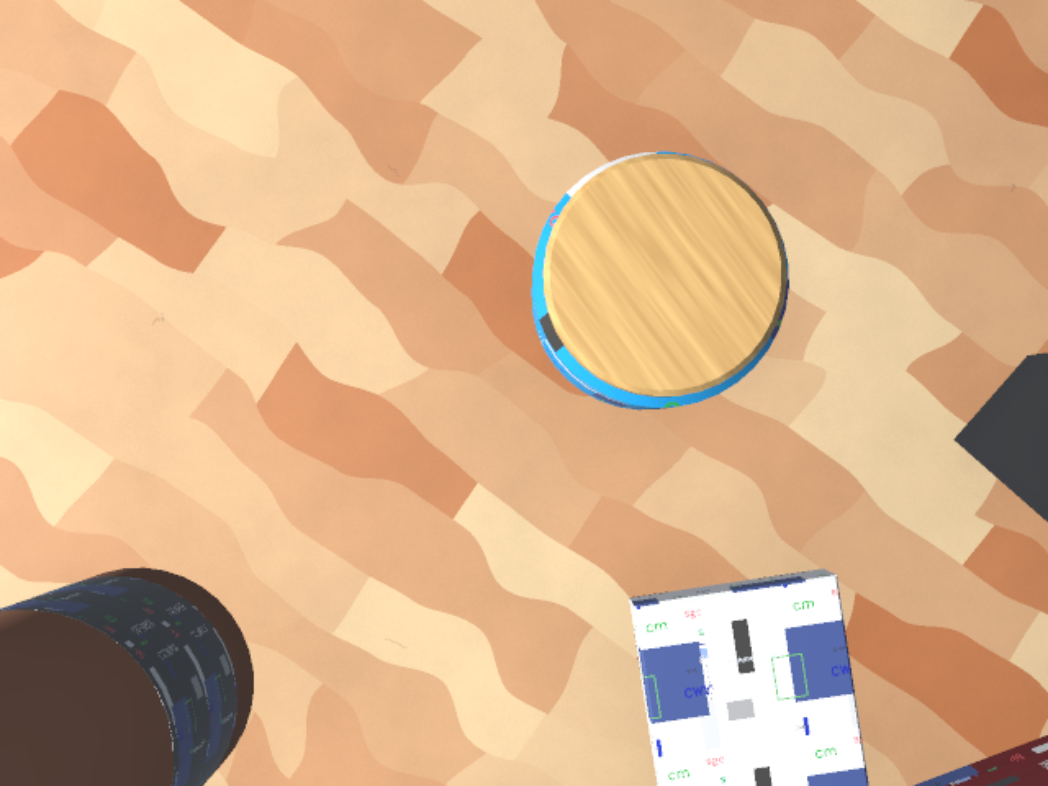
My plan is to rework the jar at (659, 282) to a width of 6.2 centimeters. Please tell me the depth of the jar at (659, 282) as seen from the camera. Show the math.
Physical size: about 8.3 cm
Opposite edges: (533, 280), (788, 280)
Apparent size = 788 - 533 = 255 px
Focal length: about 1790 px
Depth = focal length * physical size / apparent size = 1790 * 8.3 / 255 = 58.3 cm
